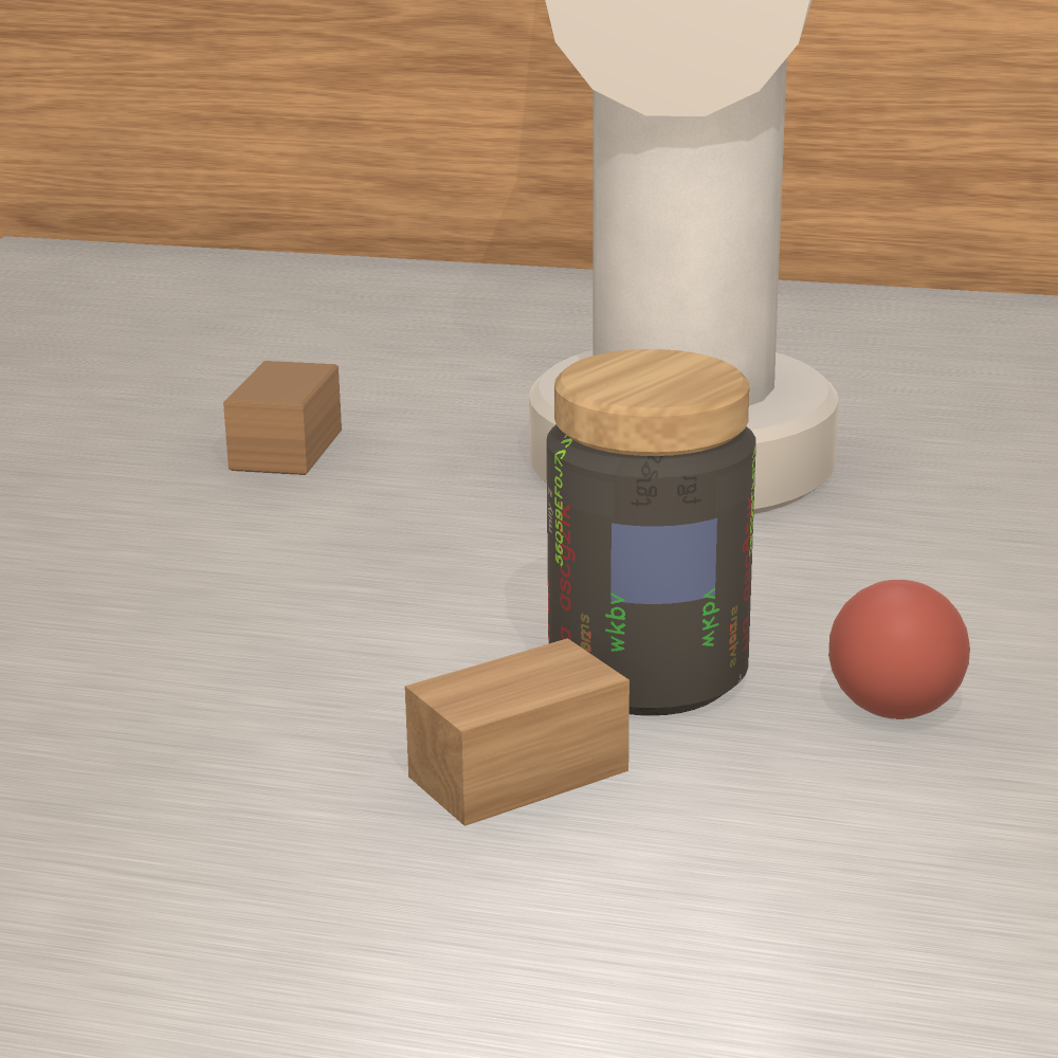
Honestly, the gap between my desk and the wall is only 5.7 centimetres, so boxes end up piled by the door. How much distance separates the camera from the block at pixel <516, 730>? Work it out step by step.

Actual size ≈ 4.4 cm
Edges: (498, 658), (539, 800)
Apparent size = √((539 - 498)² + (800 - 658)²) = 148 px
Focal length ≈ 1980 px
Distance from the camera = focal length · actual size / apparent size = 1980 · 4.4 / 148 = 58.9 cm
